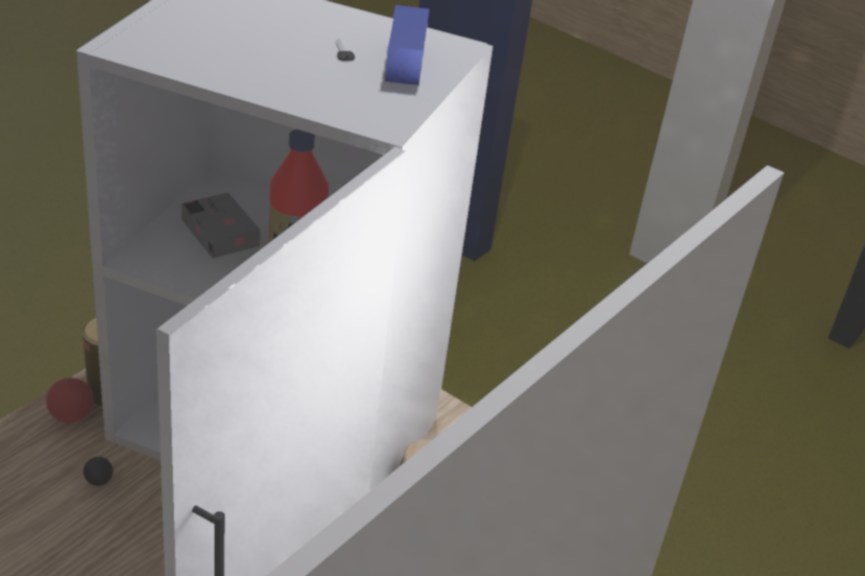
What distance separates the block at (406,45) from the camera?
1.39 m
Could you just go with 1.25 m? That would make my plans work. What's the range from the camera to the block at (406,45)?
1.39 m
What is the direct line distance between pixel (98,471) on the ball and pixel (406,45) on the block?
0.71 m
